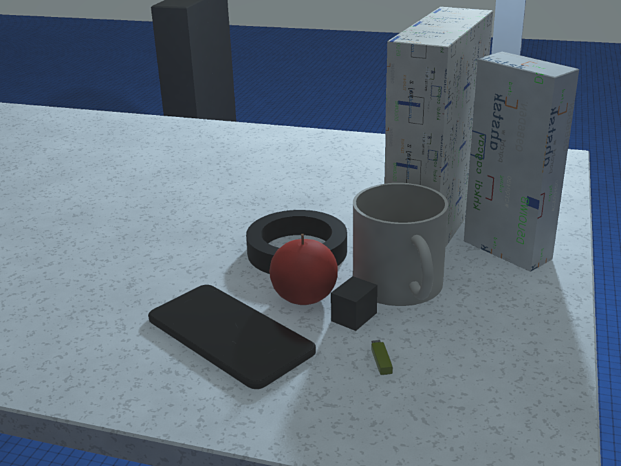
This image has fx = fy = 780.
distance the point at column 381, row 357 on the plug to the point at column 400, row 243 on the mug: 111 mm
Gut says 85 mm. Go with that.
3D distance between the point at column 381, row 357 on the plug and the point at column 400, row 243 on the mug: 111 mm
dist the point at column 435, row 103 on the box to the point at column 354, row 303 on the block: 206 mm
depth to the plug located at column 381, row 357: 658 mm
